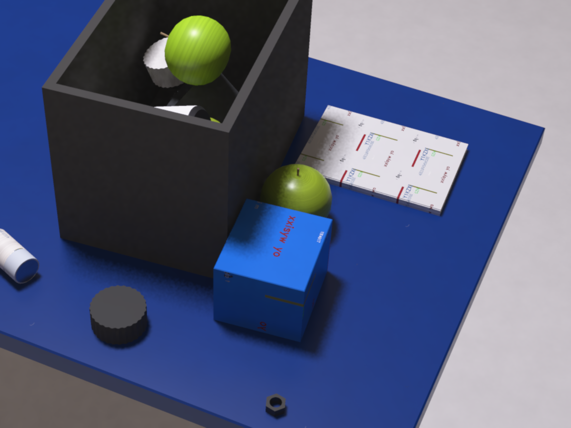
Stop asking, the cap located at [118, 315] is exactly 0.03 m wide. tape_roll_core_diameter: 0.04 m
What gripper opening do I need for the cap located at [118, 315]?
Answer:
0.03 m, going by the figure you gave.
